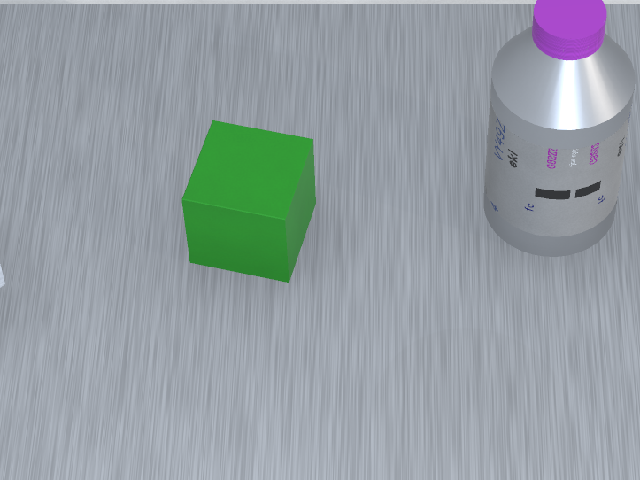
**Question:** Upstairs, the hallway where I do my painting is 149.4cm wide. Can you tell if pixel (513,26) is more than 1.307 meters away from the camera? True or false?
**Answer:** false

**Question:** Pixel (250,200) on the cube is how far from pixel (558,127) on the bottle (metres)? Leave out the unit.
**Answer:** 0.138

